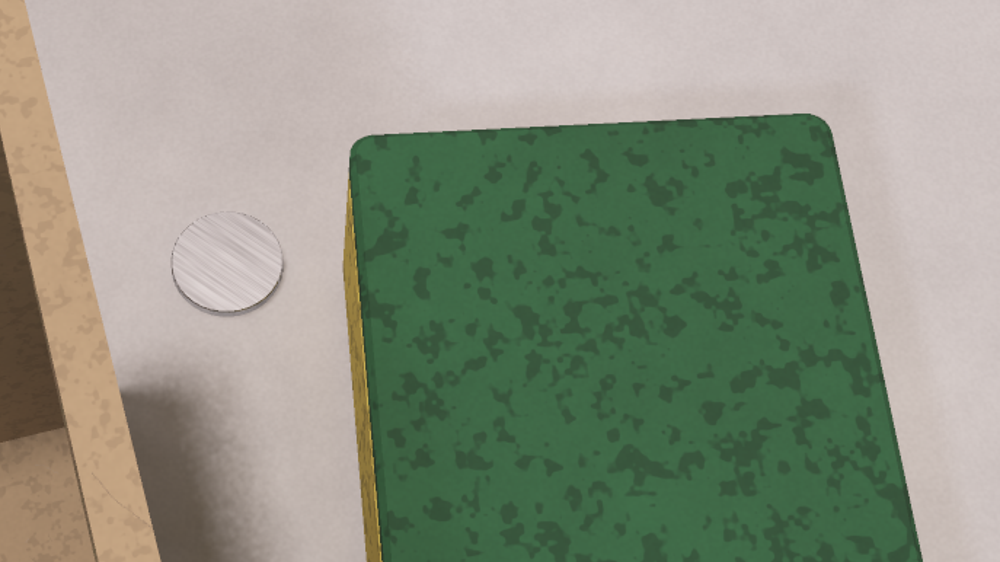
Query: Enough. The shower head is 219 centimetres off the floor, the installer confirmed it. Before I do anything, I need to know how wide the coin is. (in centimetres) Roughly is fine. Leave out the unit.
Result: 2
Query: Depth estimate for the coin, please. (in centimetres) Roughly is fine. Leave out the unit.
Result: 36
